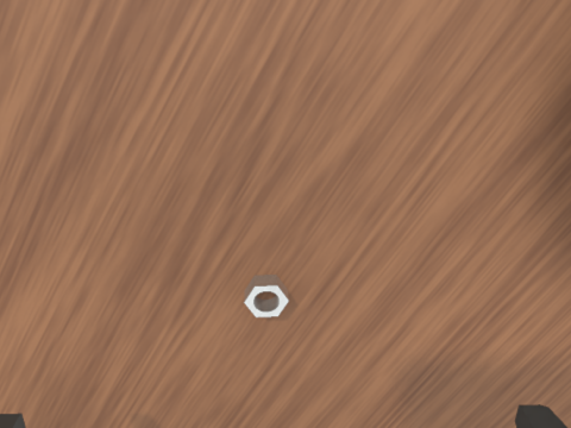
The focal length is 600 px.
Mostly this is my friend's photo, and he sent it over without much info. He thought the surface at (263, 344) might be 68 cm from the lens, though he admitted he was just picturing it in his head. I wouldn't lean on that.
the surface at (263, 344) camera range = 16.4 cm
